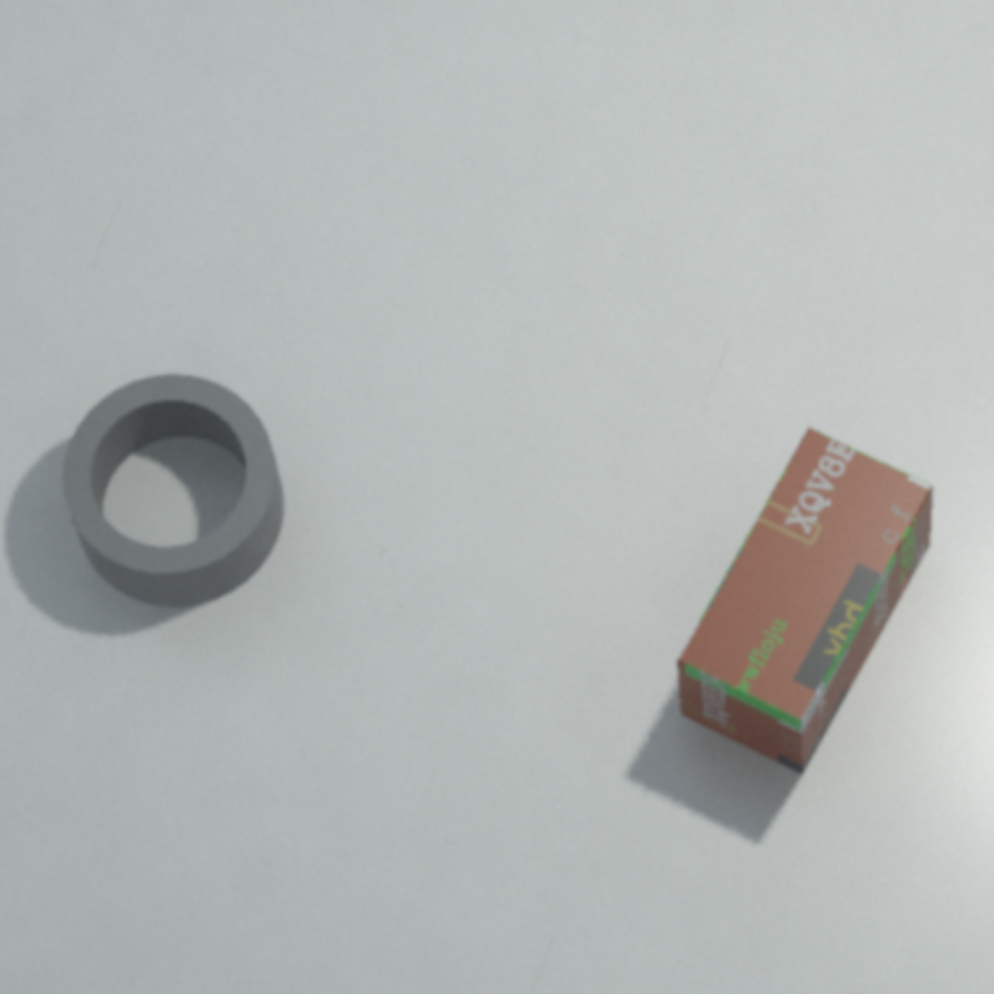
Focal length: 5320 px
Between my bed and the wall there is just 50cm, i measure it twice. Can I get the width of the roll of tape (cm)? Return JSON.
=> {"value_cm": 10}
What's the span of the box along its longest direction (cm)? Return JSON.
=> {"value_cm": 15}
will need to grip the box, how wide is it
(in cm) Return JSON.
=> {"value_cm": 8}
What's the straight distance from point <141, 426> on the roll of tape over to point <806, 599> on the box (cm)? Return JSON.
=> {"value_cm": 35}
